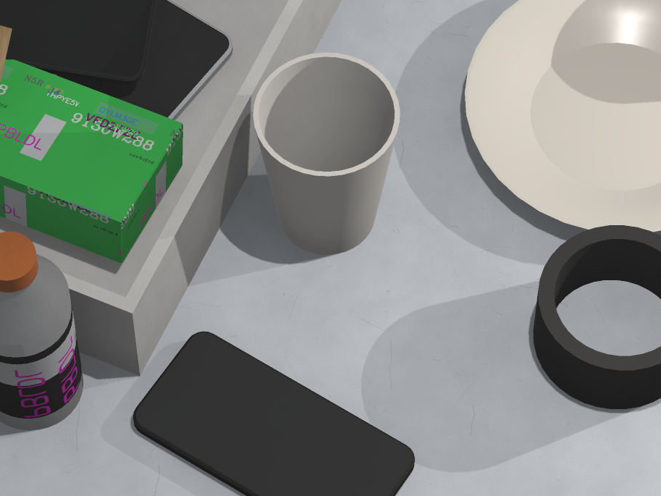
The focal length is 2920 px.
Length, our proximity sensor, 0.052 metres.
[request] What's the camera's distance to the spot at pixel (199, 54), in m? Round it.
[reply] 1.8 metres
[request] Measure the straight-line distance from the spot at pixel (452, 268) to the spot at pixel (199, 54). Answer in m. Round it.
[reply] 0.2 metres
